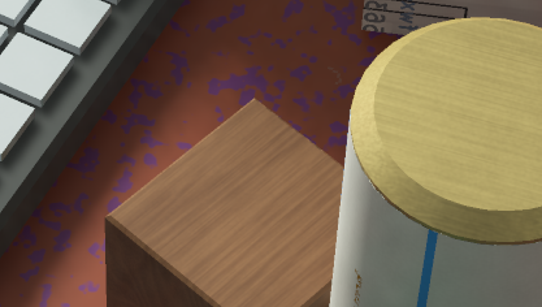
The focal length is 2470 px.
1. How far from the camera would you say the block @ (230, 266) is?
21.2 in.
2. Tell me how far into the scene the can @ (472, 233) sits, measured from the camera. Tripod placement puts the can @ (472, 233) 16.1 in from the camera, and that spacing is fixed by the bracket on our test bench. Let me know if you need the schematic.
16.1 in.
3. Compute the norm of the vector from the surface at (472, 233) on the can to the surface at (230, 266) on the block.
3.8 in.
